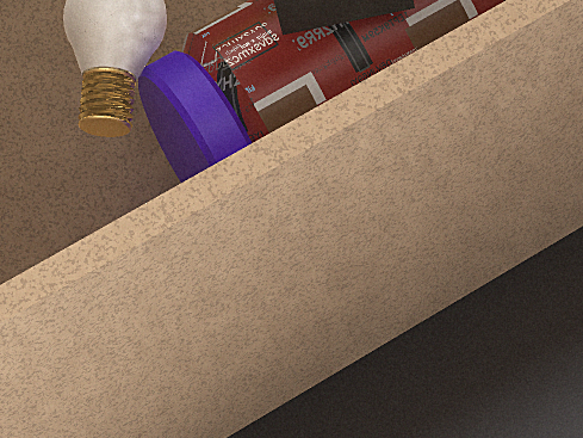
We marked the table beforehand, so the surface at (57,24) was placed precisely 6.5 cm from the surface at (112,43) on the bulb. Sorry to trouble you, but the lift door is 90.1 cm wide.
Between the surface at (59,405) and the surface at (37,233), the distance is 11.1 cm.
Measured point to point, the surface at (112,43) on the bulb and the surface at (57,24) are 6.5 cm apart.
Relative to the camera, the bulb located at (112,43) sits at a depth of 57.2 cm.
